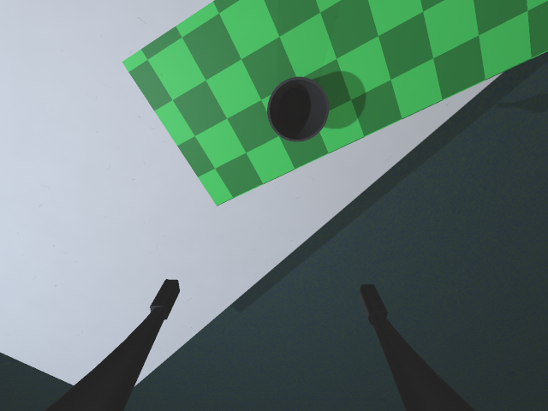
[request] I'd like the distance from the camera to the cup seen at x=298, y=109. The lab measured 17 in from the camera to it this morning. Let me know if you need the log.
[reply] 17 in
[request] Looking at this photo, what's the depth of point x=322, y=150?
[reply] 18.3 in
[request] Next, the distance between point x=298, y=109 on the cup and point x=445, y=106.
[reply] 9.4 in
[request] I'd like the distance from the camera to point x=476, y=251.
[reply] 57.6 in
